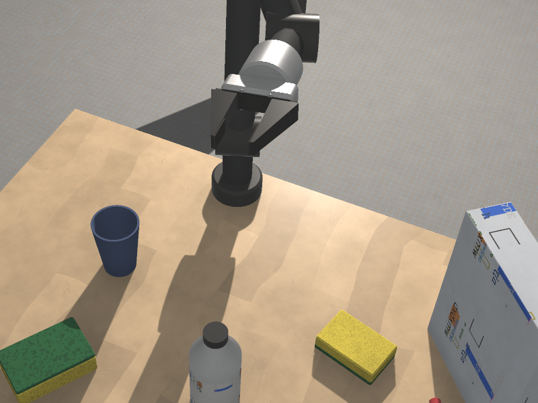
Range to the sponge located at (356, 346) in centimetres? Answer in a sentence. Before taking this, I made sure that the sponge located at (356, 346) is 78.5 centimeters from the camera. The sponge located at (356, 346) sits 78.5 centimeters from the camera.
